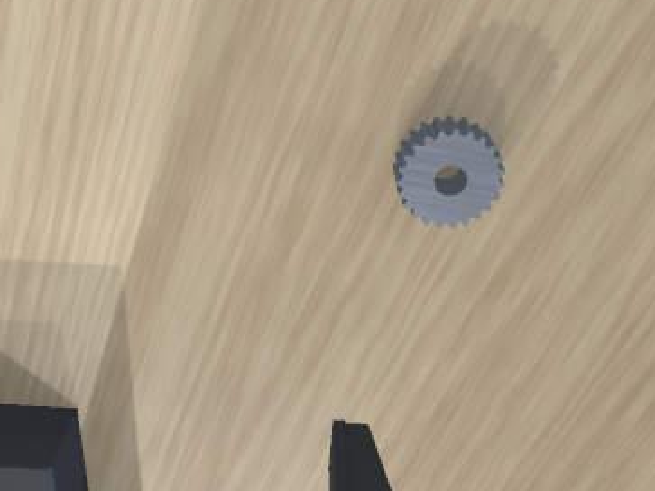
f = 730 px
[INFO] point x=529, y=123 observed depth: 18.5 centimetres.
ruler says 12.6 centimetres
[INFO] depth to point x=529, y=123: 12.6 centimetres.
